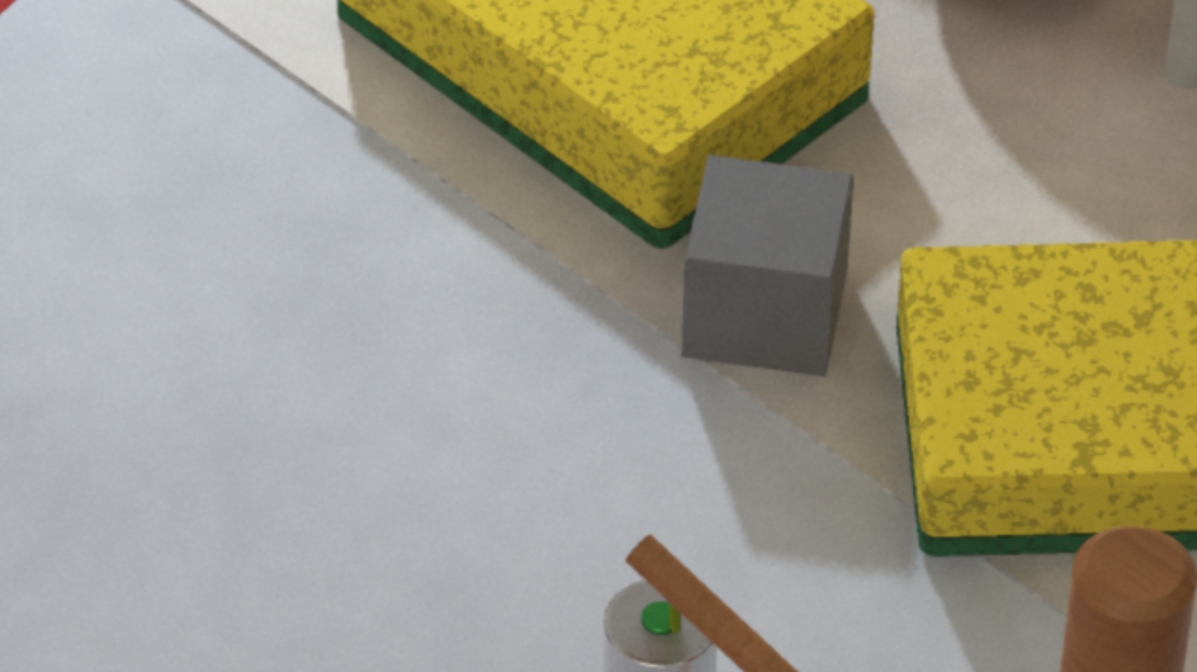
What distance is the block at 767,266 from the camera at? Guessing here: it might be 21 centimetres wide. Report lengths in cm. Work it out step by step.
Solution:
Physical size: about 3.6 cm
Endpoints: (687, 255), (846, 276)
Size in the image = sqrt((846 - 687)^2 + (276 - 255)^2) = 160 px
Focal length: about 5400 px
Distance = focal length * physical size / size in the image = 5400 * 3.6 / 160 = 121.5 cm
